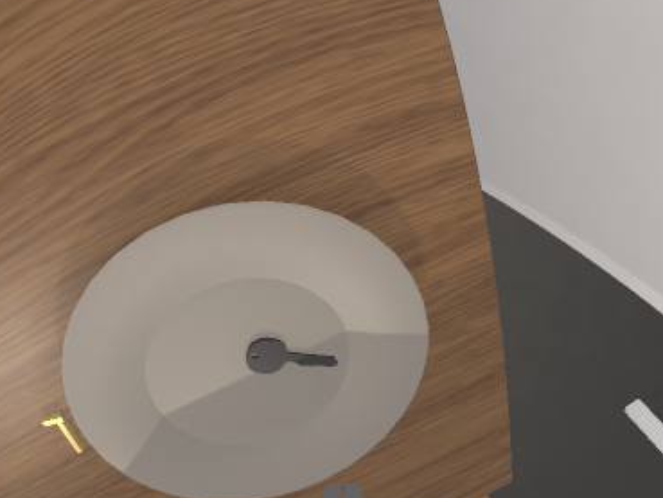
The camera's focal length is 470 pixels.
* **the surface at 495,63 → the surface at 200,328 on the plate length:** 28.3 inches.
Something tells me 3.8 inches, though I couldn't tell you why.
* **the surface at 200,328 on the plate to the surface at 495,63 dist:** 28.3 inches.
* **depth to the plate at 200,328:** 9.9 inches.
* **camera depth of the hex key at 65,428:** 9.8 inches.
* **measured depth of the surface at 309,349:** 11 inches.
